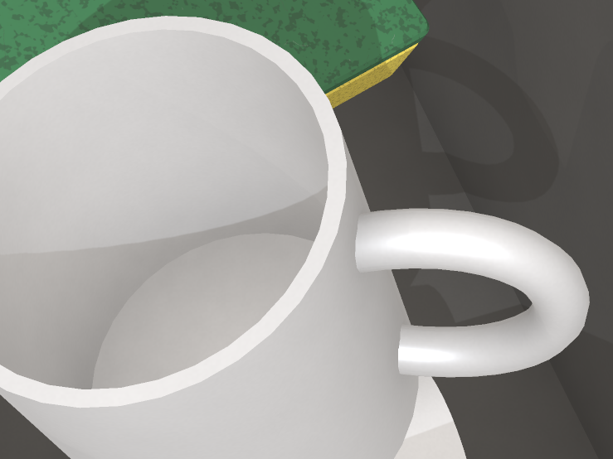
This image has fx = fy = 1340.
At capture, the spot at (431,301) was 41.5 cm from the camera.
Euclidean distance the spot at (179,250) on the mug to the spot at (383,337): 7.3 cm
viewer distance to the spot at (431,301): 41.5 cm
